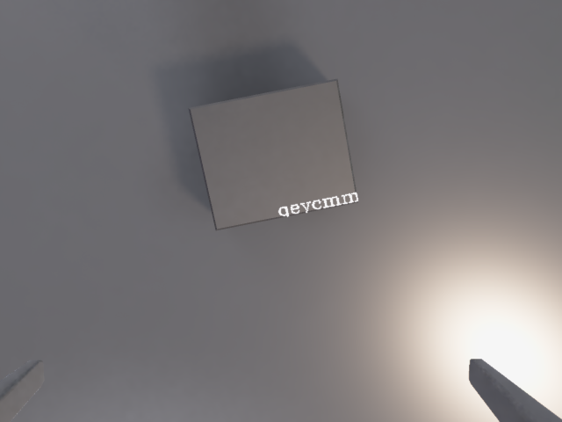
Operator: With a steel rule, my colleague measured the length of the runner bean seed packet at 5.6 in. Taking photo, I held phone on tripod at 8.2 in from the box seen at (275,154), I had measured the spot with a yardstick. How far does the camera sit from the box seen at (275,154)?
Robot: 8.2 in
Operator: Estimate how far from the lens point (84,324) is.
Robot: 9.6 in
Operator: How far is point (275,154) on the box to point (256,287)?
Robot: 2.7 in
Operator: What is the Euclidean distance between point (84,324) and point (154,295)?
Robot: 1.4 in
